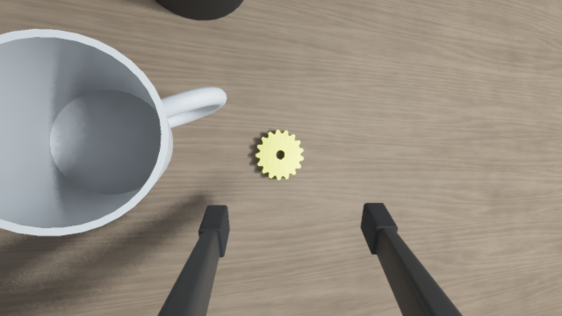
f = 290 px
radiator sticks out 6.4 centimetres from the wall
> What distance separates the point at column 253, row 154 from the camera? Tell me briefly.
Depth: 24.6 centimetres.
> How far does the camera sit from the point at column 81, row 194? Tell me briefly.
Close to 18.7 centimetres.
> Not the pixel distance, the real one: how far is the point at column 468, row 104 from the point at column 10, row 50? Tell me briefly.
Close to 38.3 centimetres.
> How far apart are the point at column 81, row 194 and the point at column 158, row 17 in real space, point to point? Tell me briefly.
It's about 13.8 centimetres.
